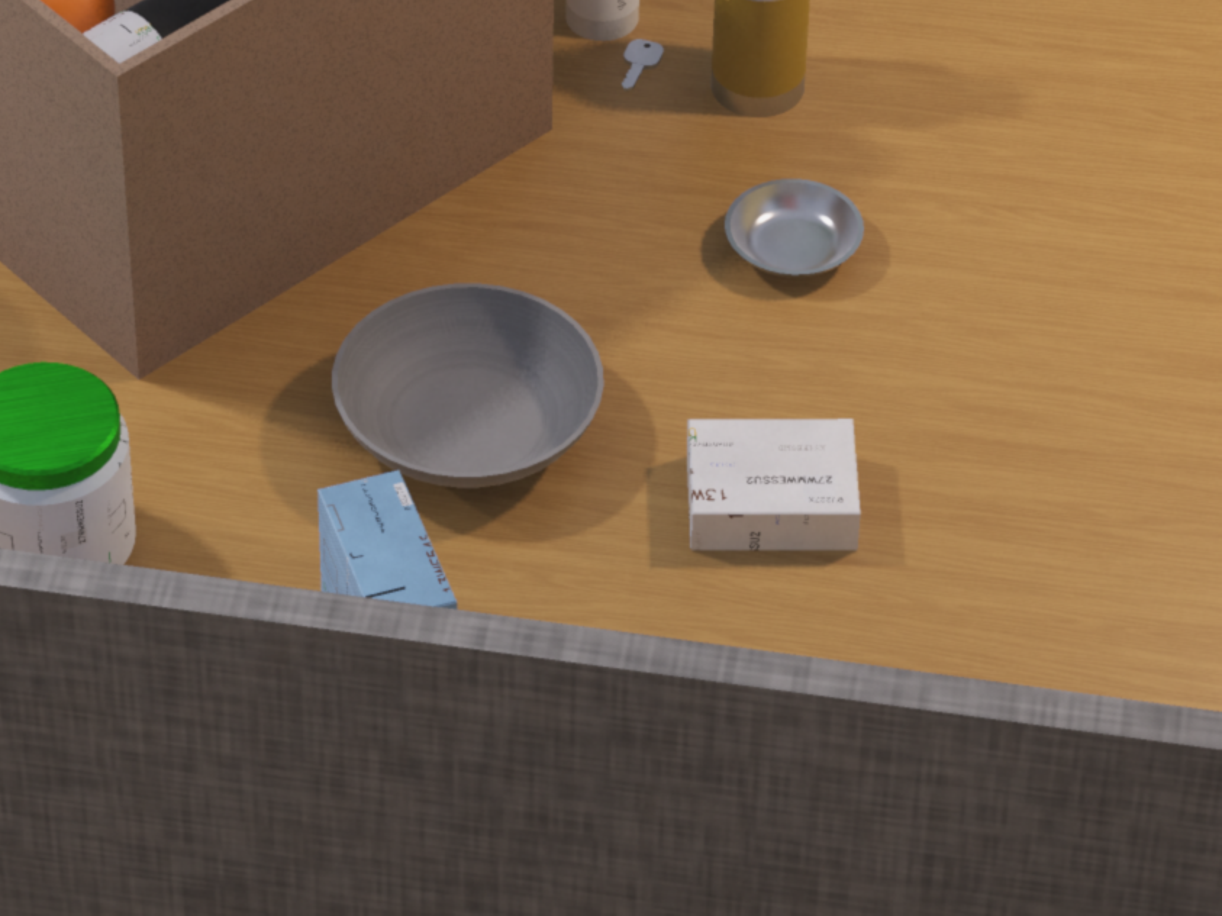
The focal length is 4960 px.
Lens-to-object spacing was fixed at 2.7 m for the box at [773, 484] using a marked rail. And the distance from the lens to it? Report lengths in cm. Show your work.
Depth ≈ 270.0 cm, as given
So the depth is 270.0 cm.
